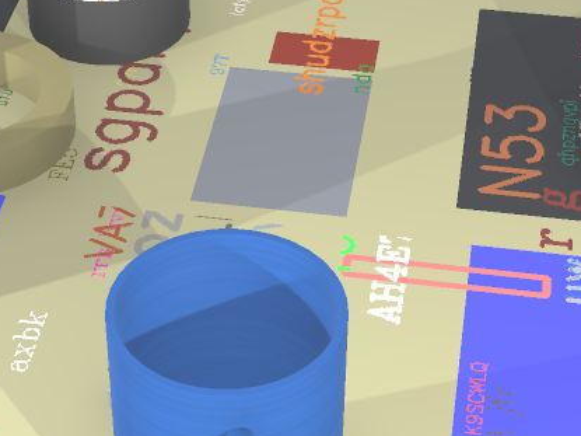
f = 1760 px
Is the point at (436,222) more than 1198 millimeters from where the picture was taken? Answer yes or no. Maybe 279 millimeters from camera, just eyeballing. No
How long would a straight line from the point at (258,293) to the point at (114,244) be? ~159 millimeters
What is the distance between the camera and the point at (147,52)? ~930 millimeters
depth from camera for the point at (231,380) ~708 millimeters
